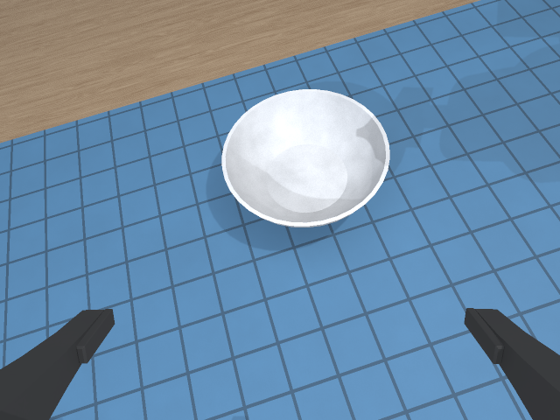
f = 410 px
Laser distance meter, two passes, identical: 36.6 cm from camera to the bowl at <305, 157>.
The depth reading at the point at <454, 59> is 40.9 cm.
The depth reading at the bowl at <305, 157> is 36.6 cm.
